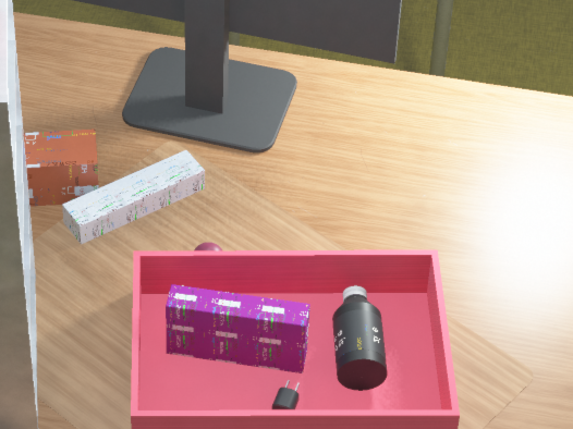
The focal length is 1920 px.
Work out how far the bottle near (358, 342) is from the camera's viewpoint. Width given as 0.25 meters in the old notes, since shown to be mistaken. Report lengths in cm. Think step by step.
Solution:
Physical size ≈ 5.8 cm
Edge pixels: (334, 340), (382, 336)
Size in pixels = √((382 − 334)² + (340 − 336)²) = 48 px
Distance from the camera = focal length × physical size / size in pixels = 1920 × 5.8 / 48 = 232.0 cm
